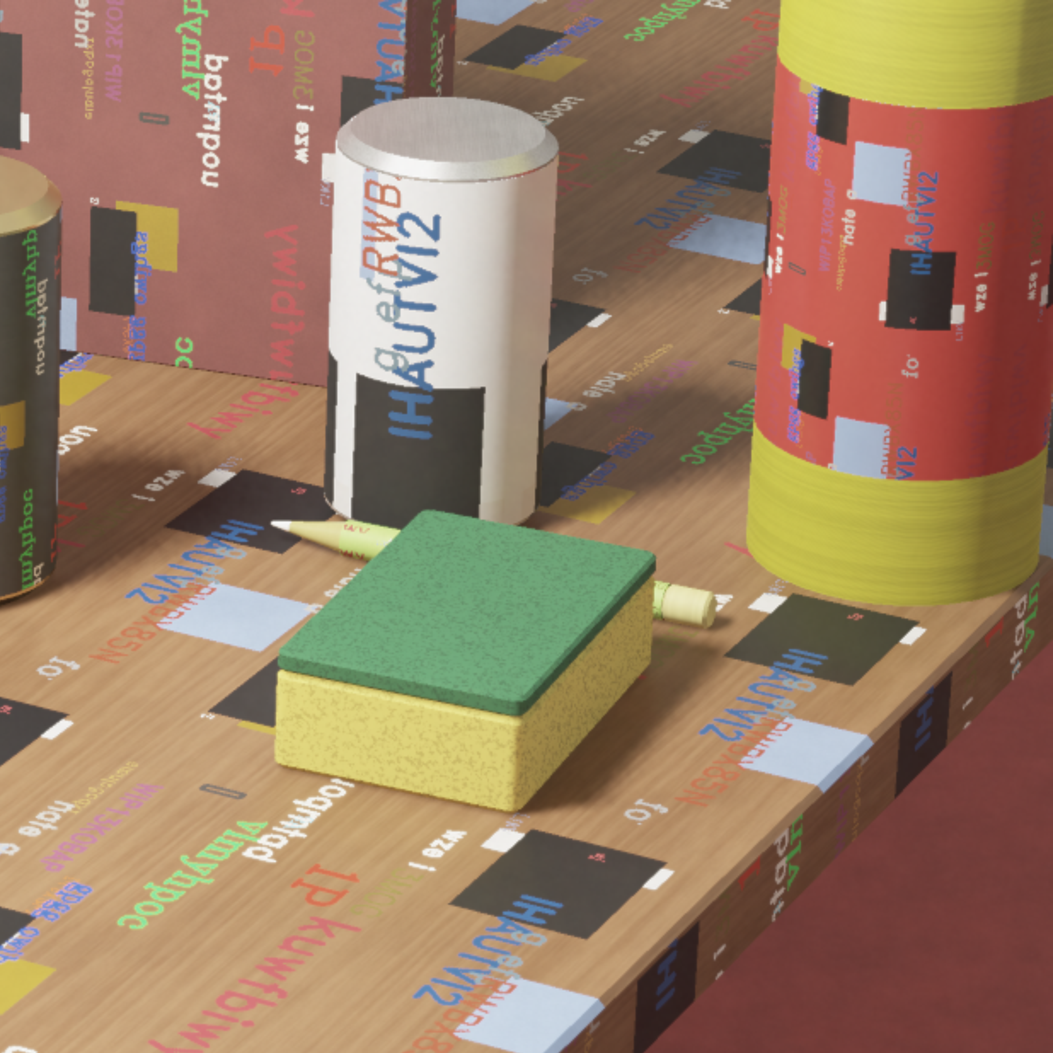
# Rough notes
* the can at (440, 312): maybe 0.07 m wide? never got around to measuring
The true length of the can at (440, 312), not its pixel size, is 0.12 m.
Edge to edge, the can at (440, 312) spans 0.06 m.
